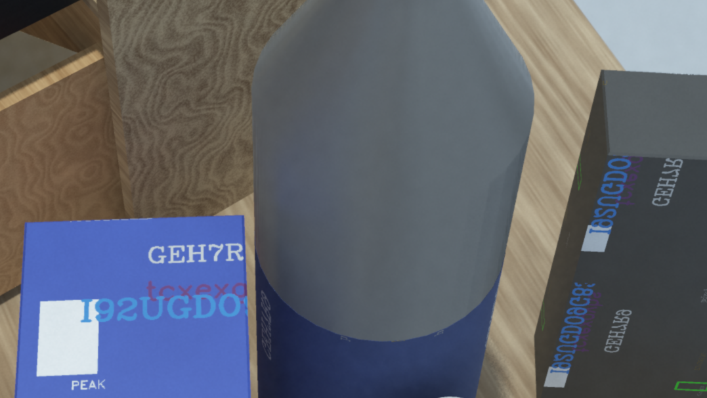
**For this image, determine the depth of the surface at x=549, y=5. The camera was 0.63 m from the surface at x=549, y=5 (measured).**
It's 0.63 m, as stated.

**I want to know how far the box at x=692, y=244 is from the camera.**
It's 0.443 m away.

